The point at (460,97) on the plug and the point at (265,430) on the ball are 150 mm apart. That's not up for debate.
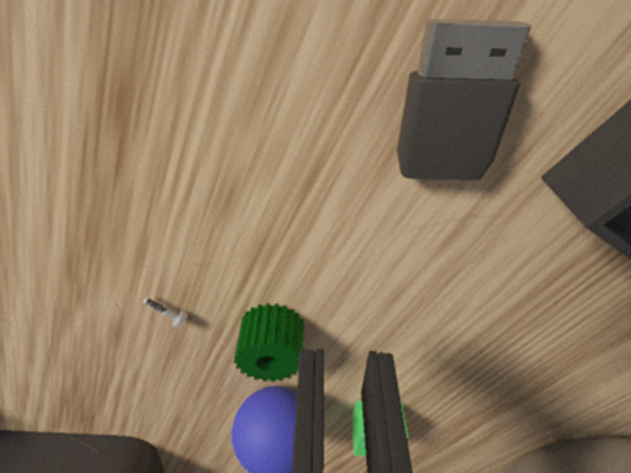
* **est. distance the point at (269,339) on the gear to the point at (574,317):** 129 mm
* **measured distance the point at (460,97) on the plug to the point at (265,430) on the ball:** 150 mm
